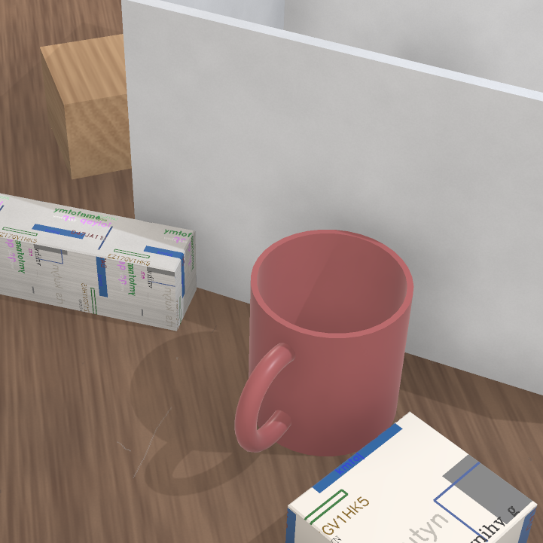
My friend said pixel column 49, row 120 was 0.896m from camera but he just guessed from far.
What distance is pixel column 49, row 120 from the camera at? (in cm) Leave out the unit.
78.6
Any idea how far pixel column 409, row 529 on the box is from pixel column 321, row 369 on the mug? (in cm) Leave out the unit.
8.1
